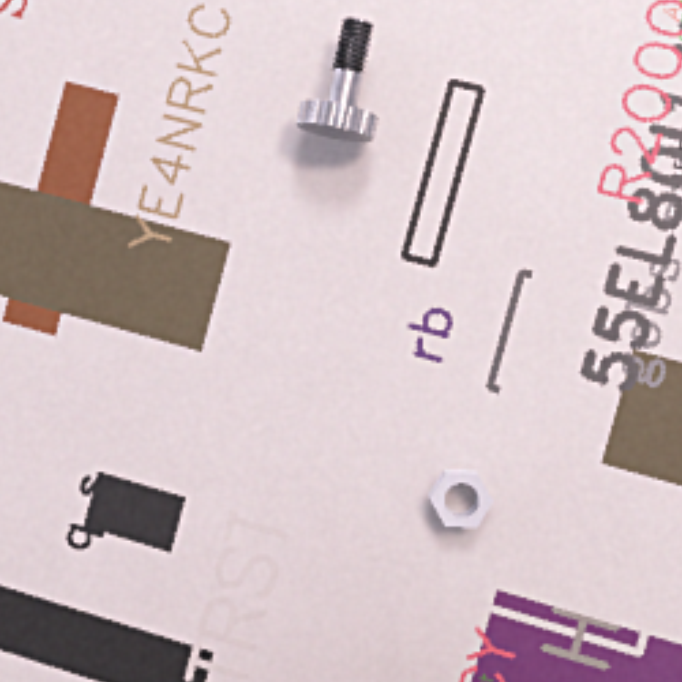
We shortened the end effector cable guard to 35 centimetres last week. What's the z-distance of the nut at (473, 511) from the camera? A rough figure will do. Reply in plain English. 27 centimetres from the camera.
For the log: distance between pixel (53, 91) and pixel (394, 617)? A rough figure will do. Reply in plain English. Roughly 16 centimetres.
